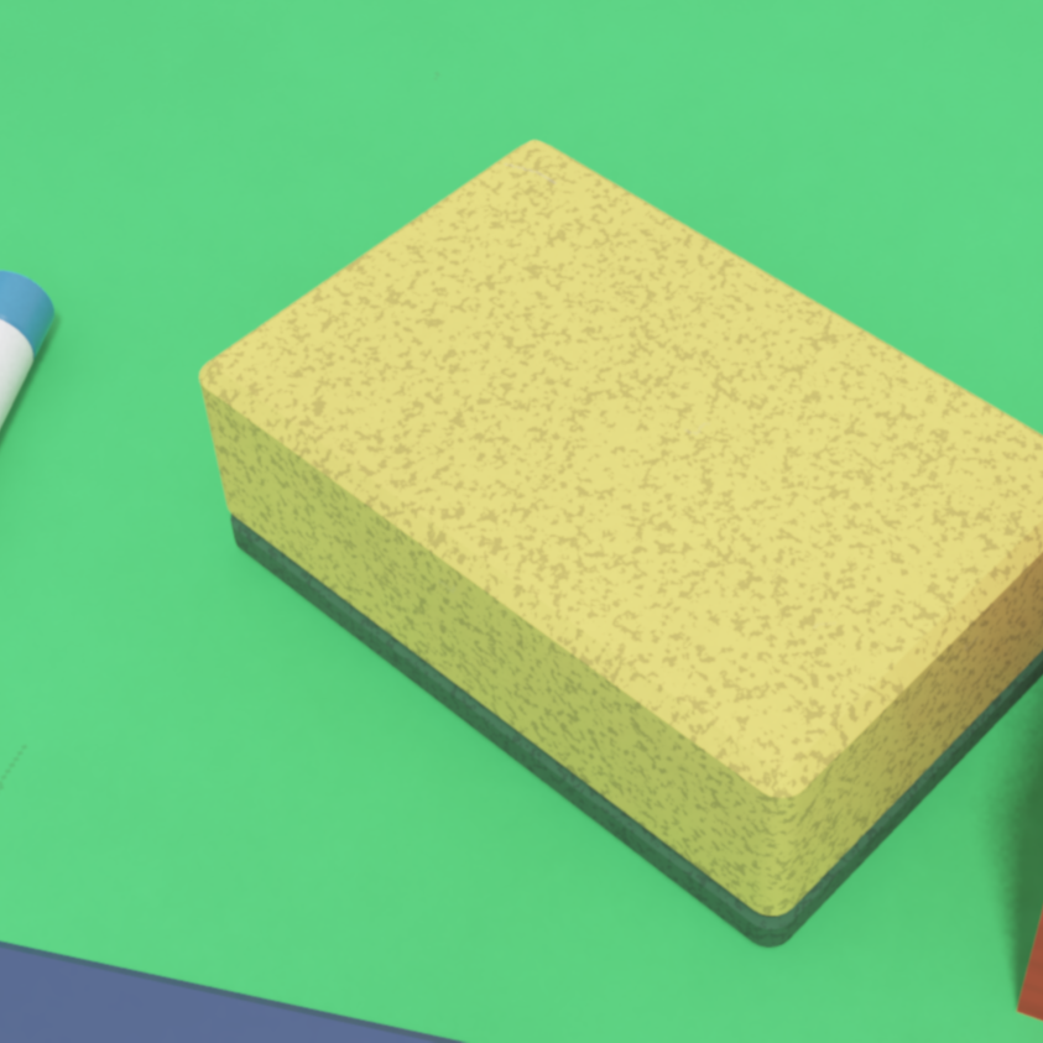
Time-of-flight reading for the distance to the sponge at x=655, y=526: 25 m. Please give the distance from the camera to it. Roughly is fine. I think there's been a mix-up: it looks like 25 cm, not 25 m.
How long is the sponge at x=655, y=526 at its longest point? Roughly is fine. Around 10 cm
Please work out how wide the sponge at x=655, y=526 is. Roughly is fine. Around 7 cm
